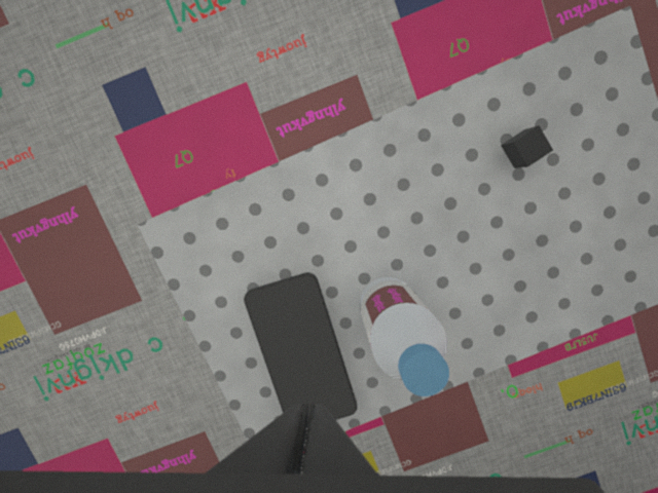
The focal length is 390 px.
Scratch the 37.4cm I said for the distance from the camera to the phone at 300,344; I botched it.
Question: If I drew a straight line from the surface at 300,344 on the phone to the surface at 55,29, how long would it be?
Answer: ~36.8cm.

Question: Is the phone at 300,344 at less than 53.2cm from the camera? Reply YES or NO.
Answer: YES.

